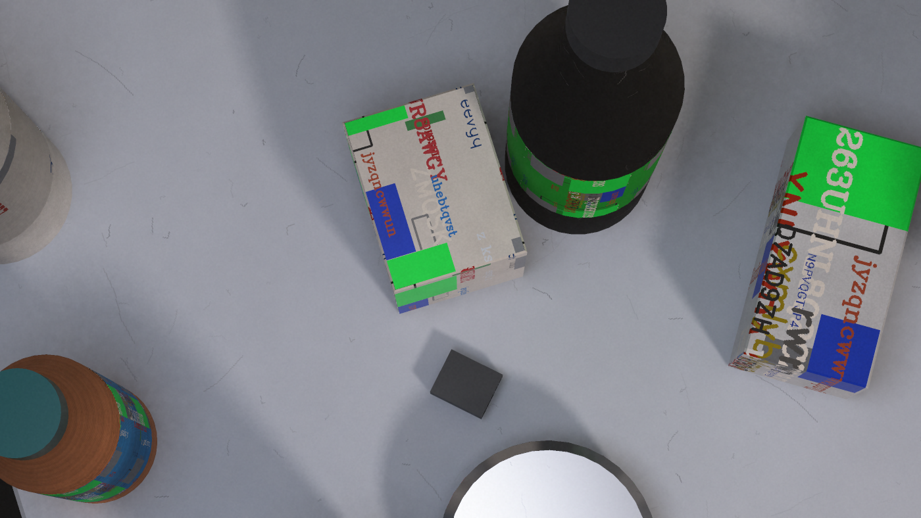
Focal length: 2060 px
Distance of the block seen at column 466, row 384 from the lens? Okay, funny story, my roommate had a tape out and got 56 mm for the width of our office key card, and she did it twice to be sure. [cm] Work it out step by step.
Real span ≈ 2.3 cm
Opposite edges: (440, 371), (491, 396)
Apparent span = √((491 − 440)² + (396 − 371)²) = 57 px
Distance from the camera = focal length × real span ÷ apparent span = 2060 × 2.3 ÷ 57 = 83.1 cm
